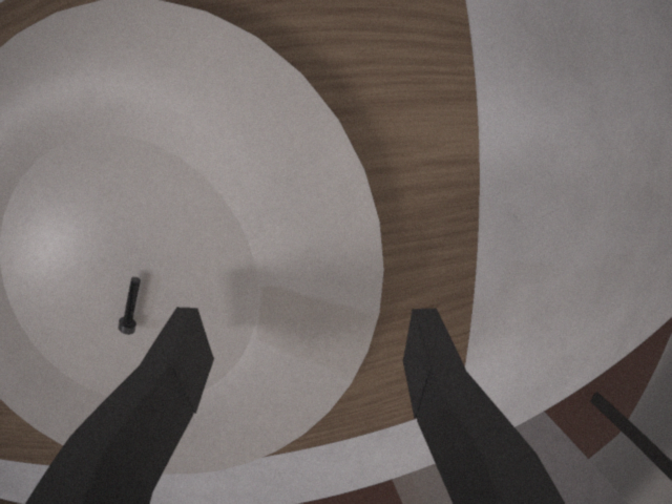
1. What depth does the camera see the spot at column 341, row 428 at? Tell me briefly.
16.9 cm from the camera.
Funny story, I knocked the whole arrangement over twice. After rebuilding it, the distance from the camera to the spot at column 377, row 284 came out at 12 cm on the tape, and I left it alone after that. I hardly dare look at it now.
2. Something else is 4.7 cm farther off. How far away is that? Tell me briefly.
It works out to 16.7 cm.
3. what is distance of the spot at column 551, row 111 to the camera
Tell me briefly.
The camera is 13.1 cm from the spot at column 551, row 111.
